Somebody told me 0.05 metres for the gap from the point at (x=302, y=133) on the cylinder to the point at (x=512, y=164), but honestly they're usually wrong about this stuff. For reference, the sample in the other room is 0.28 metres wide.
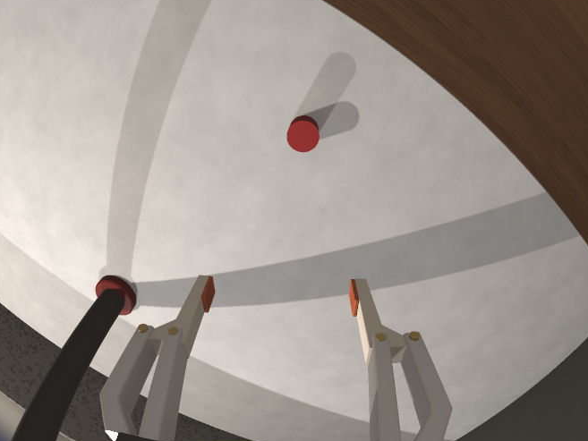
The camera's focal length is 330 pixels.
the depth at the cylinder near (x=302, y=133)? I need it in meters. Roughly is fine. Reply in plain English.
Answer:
In camera coordinates, the cylinder near (x=302, y=133) has a depth of 0.39 metres.
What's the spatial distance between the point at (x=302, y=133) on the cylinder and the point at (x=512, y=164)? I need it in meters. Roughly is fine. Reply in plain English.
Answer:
Taking depth into account, the point at (x=302, y=133) on the cylinder and the point at (x=512, y=164) are 0.34 metres apart.
